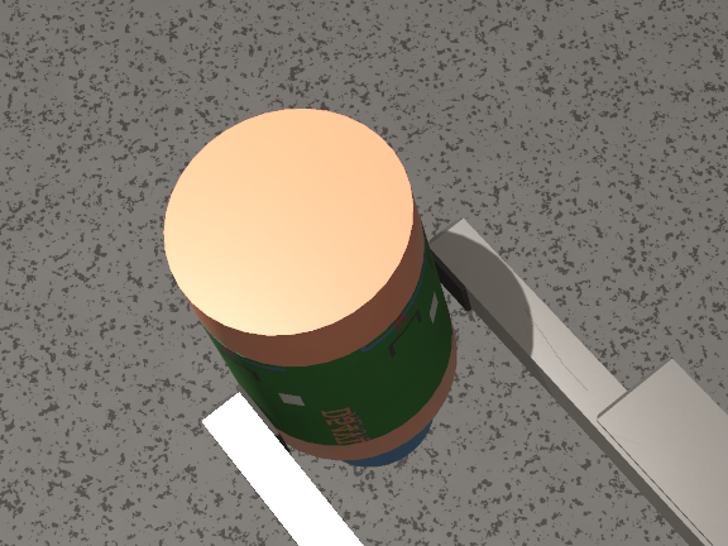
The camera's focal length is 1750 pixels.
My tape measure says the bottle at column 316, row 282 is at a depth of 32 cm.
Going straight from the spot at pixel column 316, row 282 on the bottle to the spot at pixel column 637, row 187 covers 117.5 cm.
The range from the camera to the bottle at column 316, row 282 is 32 cm.
